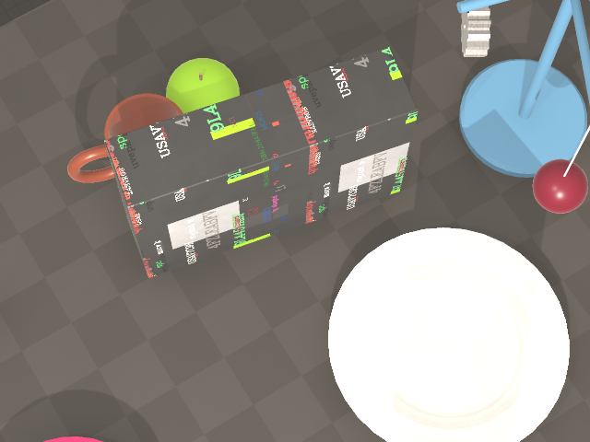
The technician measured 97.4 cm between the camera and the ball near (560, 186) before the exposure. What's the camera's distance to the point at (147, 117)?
roughly 109.5 cm
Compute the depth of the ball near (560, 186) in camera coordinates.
97.4 cm
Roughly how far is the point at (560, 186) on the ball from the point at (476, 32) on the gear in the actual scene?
roughly 14.1 cm
